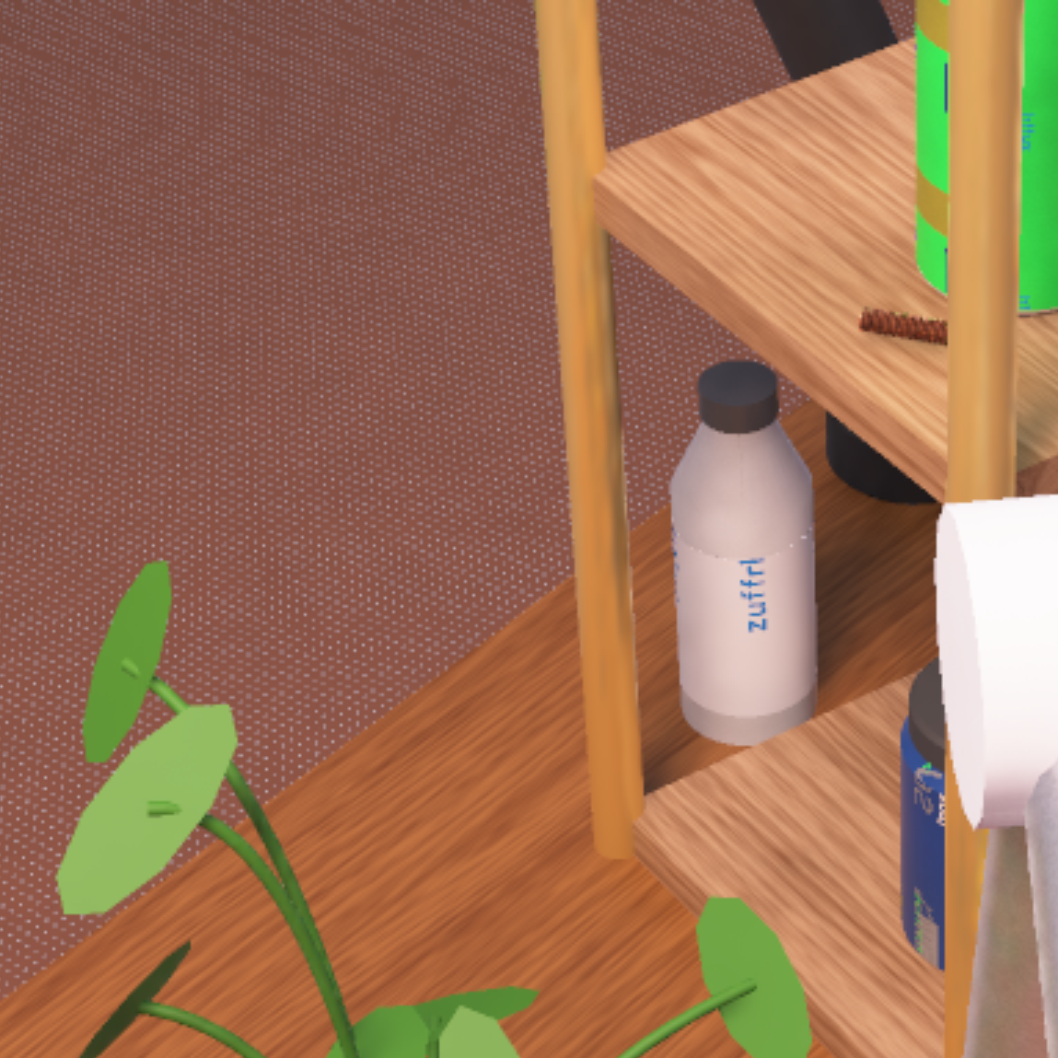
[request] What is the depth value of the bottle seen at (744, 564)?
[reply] 1.48 m
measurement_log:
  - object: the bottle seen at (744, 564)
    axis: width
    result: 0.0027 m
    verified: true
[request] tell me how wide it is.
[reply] About 0.05 m, going by the photo. Is 0.0027 m a typo?
